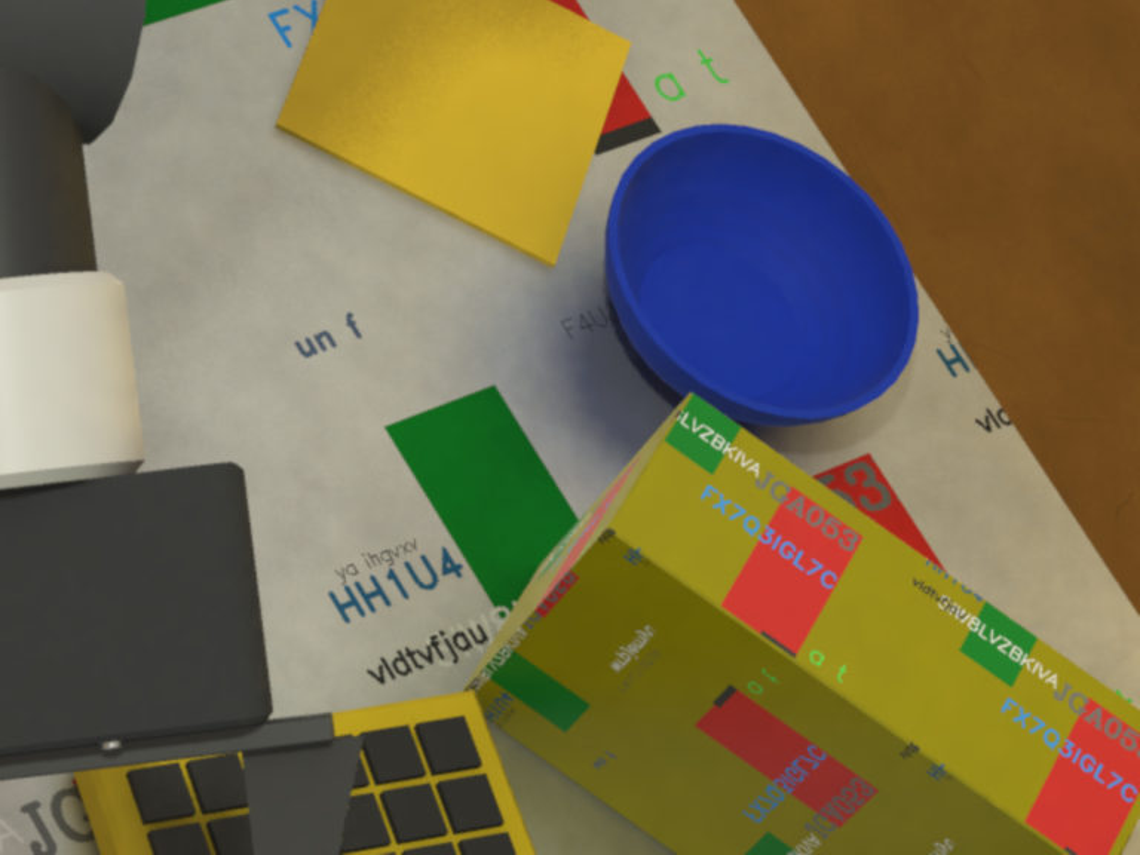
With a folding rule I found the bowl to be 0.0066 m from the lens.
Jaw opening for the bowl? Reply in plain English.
The bowl: about 0.1 m.
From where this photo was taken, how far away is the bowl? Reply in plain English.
0.0066 m can't be right. It looks like about 1.7 m.
